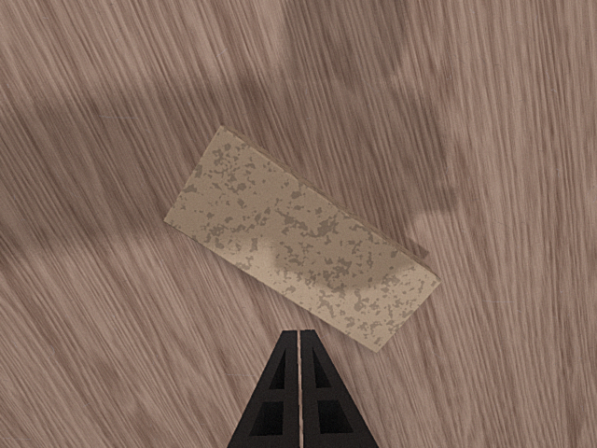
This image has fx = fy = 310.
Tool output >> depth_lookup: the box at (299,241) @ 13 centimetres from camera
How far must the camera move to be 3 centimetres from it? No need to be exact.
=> 10 centimetres
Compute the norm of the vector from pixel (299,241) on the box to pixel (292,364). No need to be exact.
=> ~6 centimetres
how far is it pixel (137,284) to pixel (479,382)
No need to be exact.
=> ~20 centimetres
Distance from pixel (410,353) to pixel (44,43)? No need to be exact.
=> ~23 centimetres
